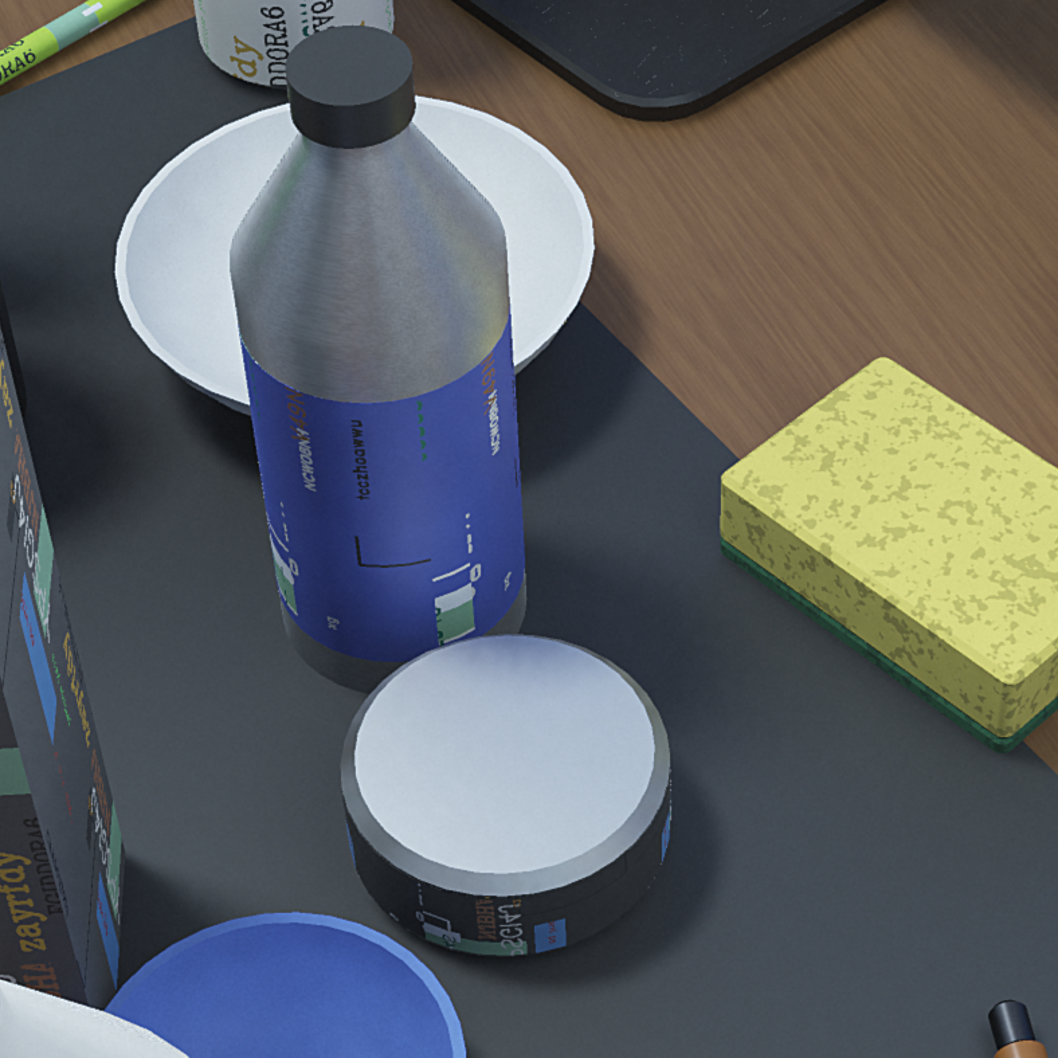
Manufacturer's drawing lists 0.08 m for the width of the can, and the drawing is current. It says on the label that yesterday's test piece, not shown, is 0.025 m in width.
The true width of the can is 0.08 m.
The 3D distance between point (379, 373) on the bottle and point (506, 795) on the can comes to 0.11 m.
